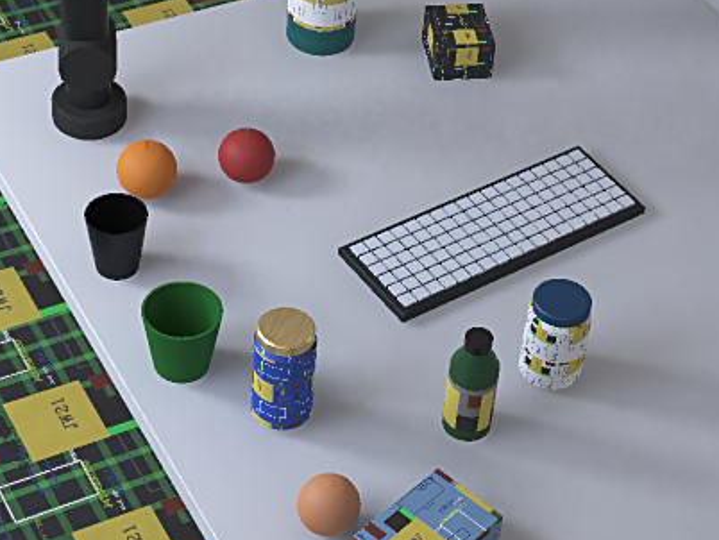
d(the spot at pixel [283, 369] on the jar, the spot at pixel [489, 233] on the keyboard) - 0.4 metres
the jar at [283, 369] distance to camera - 2.22 metres
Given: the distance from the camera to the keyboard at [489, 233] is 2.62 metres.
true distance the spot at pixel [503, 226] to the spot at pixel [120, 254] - 0.47 metres
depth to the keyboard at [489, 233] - 2.62 metres
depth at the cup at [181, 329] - 2.47 metres
